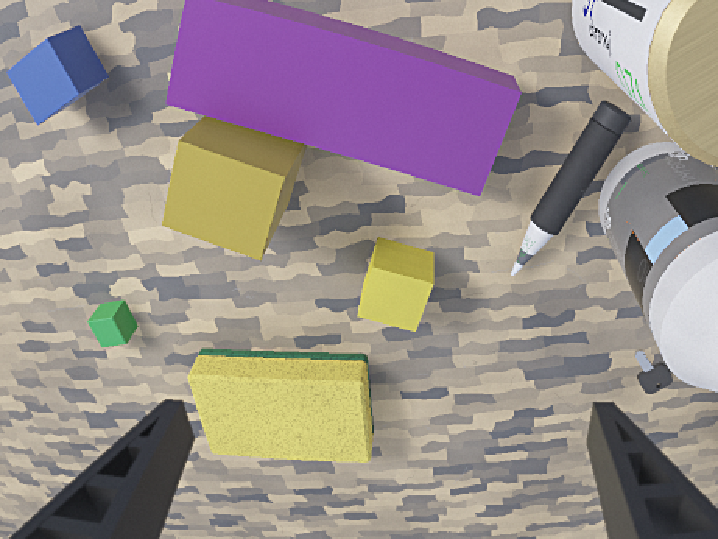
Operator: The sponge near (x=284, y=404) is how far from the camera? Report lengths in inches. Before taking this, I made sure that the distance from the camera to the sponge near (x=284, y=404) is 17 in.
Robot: 17
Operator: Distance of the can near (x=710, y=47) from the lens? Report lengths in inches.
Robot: 7
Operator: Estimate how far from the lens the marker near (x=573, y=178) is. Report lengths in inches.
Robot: 13
